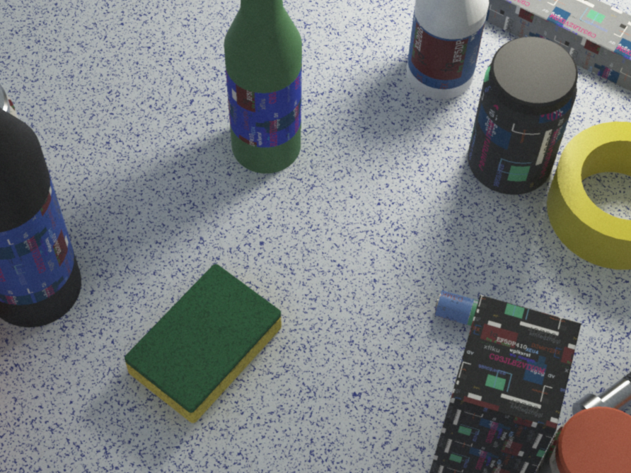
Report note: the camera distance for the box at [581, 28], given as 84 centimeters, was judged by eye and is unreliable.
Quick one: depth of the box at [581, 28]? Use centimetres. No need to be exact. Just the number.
110
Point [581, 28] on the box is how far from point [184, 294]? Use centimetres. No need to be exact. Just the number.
42
